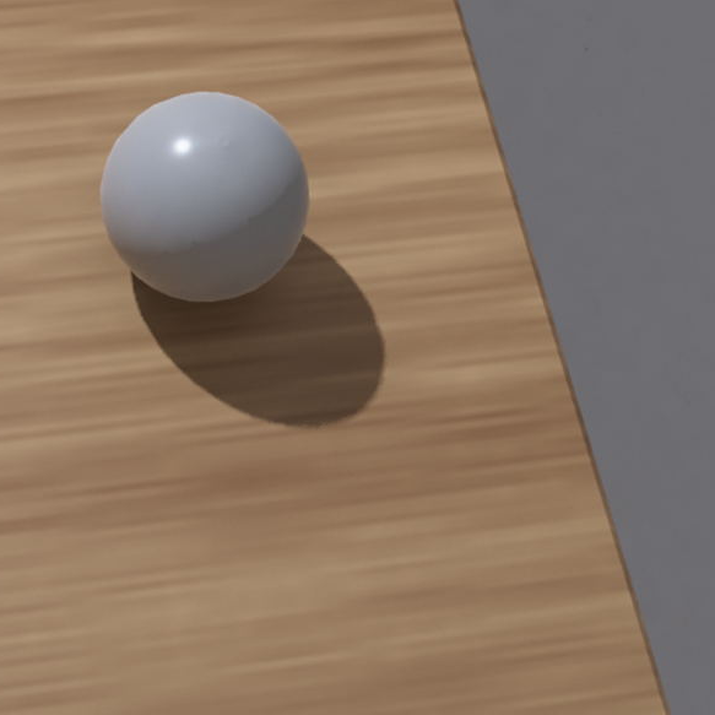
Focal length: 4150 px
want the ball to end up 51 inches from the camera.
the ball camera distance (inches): 33
